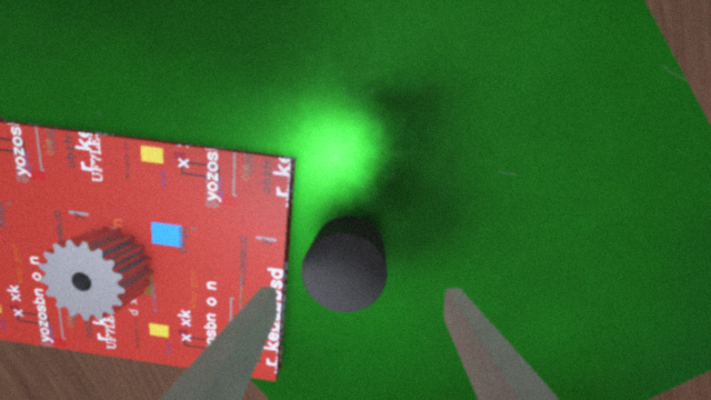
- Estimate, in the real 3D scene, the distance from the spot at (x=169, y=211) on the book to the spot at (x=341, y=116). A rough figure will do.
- ~0.11 m
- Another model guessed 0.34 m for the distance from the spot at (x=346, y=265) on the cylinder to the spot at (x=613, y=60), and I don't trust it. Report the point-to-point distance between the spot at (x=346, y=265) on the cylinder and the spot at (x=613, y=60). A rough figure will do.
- ~0.17 m
